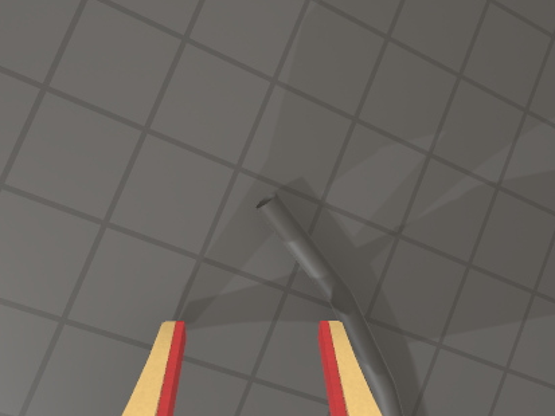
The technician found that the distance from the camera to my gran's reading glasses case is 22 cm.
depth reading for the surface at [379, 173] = 11 cm
